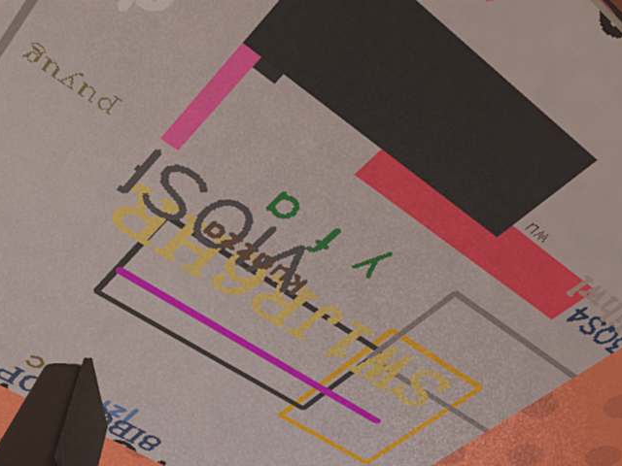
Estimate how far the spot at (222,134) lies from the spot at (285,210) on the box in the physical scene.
About 0.023 m
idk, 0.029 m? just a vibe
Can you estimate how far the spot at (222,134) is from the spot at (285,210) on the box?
About 0.023 m
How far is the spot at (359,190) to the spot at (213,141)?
About 0.033 m
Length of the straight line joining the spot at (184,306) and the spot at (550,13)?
About 0.107 m
